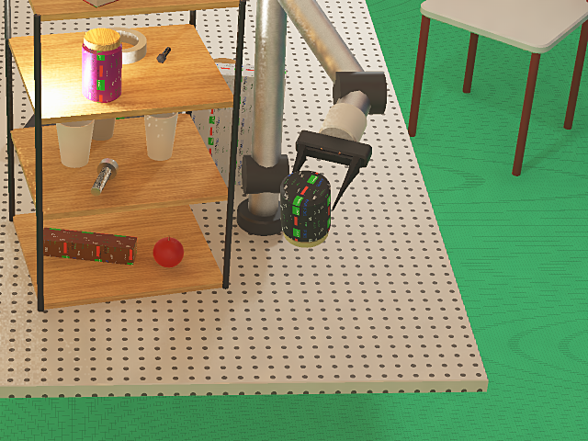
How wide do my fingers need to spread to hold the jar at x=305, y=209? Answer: The span of the jar at x=305, y=209 from edge to edge is 0.08m.
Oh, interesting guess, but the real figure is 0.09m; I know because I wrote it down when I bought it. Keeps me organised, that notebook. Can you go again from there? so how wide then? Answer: Width-wise, the jar at x=305, y=209 comes in at 0.09m.
